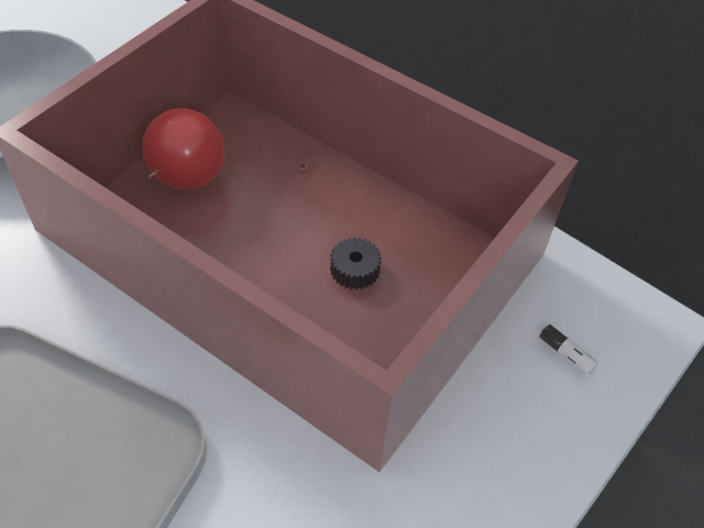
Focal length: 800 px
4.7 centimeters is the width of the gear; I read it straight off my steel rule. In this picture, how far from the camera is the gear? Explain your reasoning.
Physical span = 4.7 cm (given)
Endpoints: (330, 264), (380, 264)
Apparent span = 380 - 330 = 50 px
Depth = focal length · physical span / apparent span = 800 · 4.7 / 50 = 75.2 cm
